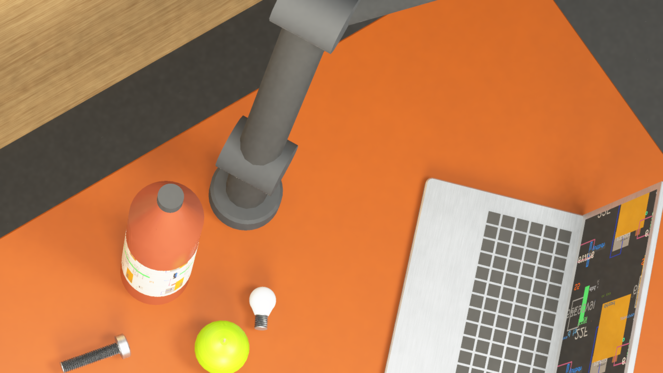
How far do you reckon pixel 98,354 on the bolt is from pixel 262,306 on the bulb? 0.21 m
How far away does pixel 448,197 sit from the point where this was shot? 3.04 m
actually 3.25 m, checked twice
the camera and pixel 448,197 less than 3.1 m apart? no
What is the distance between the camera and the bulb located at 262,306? 3.15 m
